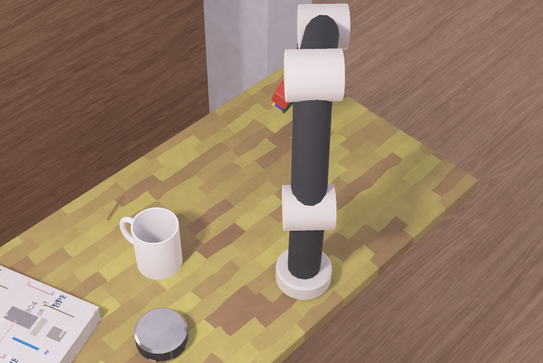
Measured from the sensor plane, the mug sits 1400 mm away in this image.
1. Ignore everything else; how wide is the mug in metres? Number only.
0.08
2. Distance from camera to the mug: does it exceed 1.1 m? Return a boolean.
true
